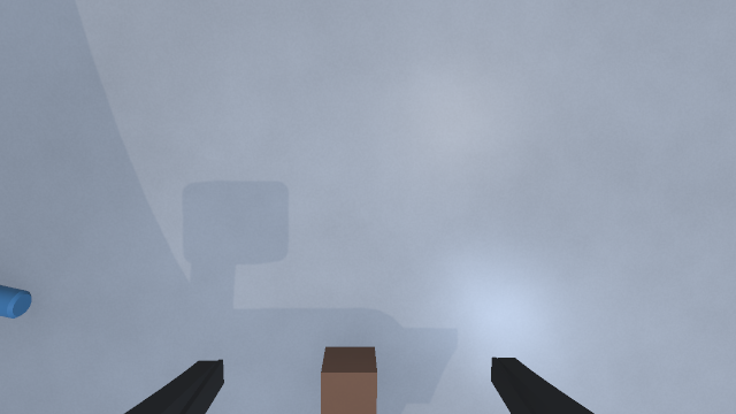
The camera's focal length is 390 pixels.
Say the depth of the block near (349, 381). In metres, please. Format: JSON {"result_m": 0.125}
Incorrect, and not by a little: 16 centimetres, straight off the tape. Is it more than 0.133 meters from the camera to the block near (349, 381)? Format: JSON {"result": true}
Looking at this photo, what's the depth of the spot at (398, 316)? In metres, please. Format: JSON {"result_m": 0.182}
